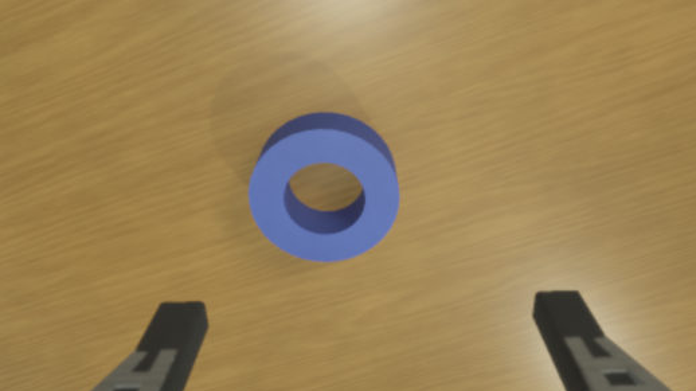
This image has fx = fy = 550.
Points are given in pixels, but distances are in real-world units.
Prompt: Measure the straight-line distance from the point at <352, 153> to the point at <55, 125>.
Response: approx. 11.9 centimetres

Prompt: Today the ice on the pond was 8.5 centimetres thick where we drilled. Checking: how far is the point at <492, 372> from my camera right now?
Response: approx. 28.4 centimetres

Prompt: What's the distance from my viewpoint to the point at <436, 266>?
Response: approx. 25.3 centimetres

